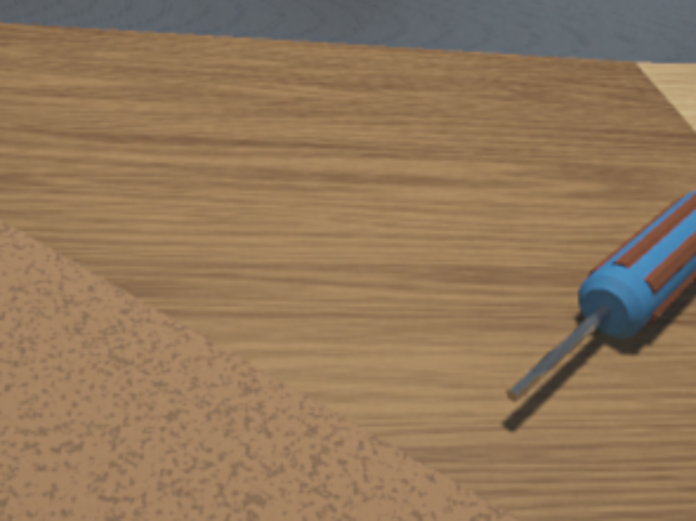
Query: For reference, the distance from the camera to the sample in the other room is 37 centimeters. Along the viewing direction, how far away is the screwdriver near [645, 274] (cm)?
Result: About 23.8 centimeters
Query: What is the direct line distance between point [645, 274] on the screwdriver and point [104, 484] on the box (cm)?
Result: About 16.2 centimeters
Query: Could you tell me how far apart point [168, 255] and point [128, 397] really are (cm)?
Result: About 8.2 centimeters
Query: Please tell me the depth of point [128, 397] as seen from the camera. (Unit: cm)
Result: About 17.5 centimeters
